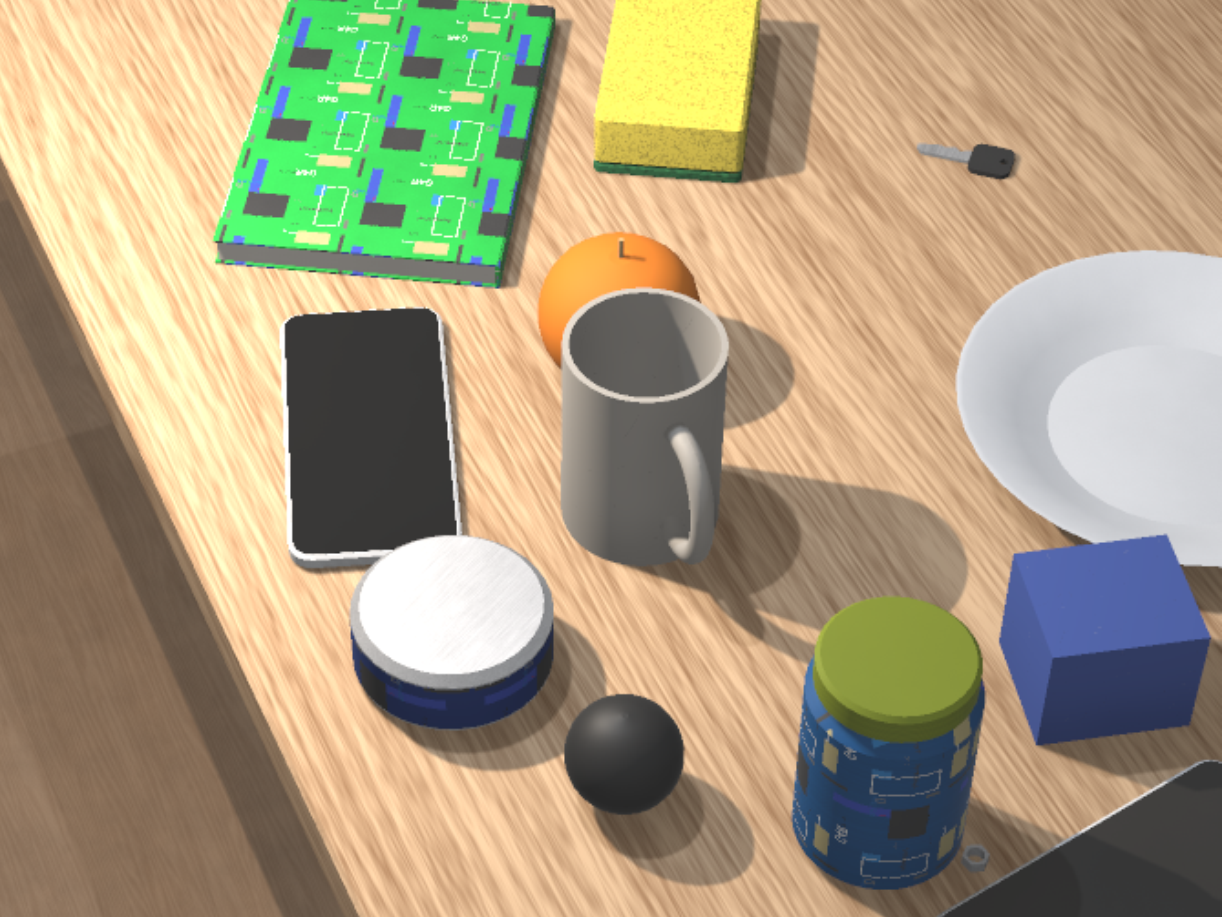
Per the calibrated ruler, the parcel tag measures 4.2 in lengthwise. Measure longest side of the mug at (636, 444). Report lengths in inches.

4.7 in

